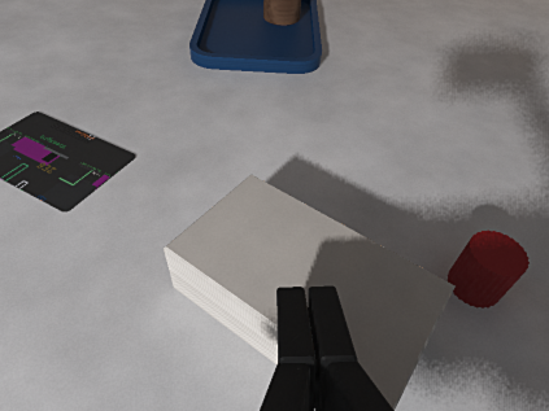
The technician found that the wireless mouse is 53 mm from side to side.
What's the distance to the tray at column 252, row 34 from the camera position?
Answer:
About 351 mm from the camera.
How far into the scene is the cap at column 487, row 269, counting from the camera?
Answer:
It's roughly 163 mm from the lens.
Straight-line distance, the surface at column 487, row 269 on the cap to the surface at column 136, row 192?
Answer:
Just about 175 mm.
